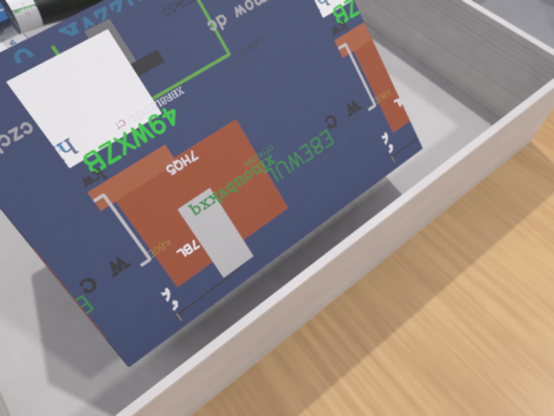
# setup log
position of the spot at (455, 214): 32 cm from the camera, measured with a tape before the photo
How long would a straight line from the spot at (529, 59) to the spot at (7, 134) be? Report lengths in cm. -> 31.4
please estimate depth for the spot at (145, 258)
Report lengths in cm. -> 22.8
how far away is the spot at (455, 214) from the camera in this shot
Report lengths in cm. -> 32
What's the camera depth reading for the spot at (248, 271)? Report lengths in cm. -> 24.9
